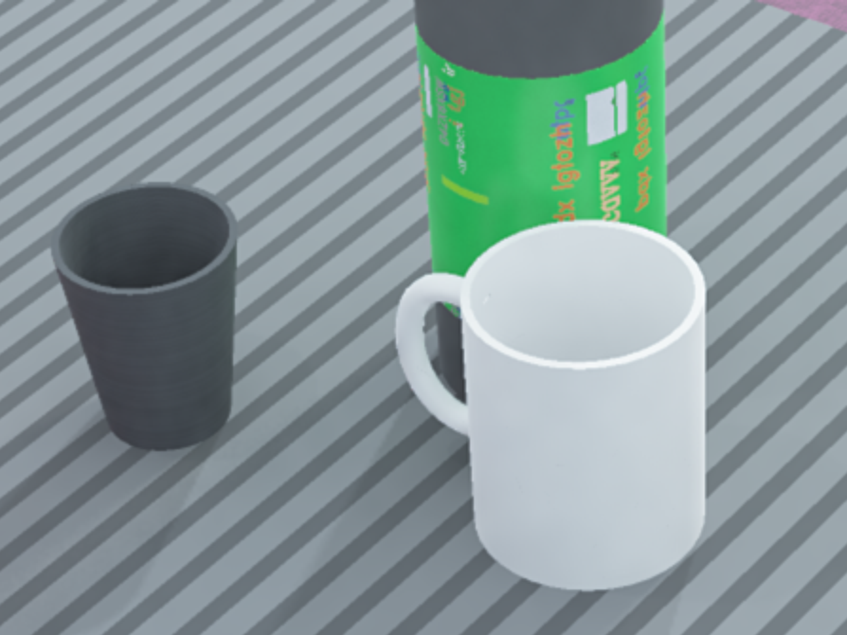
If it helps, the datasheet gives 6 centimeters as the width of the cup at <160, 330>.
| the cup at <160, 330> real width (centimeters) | 6 |
